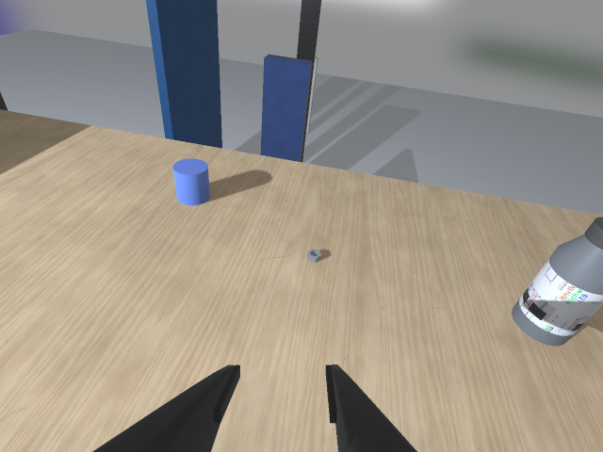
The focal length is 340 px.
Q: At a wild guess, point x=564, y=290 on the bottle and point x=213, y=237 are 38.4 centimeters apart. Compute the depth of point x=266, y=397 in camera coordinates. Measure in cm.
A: The distance from the camera to point x=266, y=397 is 24.2cm.
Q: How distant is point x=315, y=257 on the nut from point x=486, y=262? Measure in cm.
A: The Euclidean distance from point x=315, y=257 on the nut to point x=486, y=262 measures 19.7cm.
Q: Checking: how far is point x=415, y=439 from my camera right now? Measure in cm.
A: Seen from the camera, point x=415, y=439 lies at a depth of 23cm.
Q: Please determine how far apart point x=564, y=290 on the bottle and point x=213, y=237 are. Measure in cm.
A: The vector from point x=564, y=290 on the bottle to point x=213, y=237 has a length of 32.2cm.
